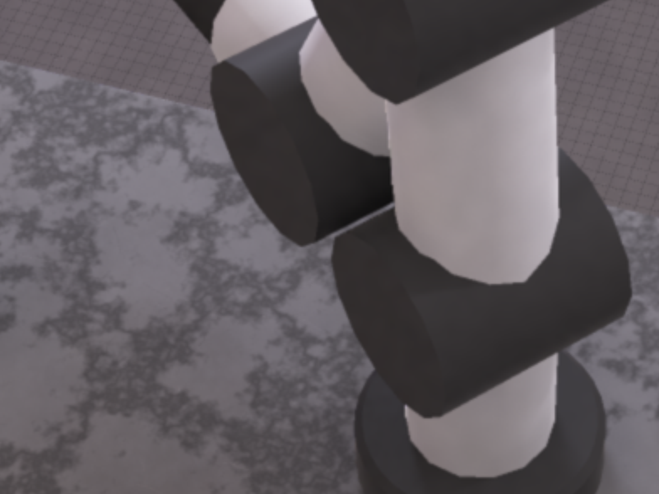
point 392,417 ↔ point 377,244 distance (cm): 15
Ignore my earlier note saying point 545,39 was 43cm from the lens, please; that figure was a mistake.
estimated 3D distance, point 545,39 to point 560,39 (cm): 170
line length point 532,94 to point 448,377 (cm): 14
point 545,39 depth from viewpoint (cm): 104
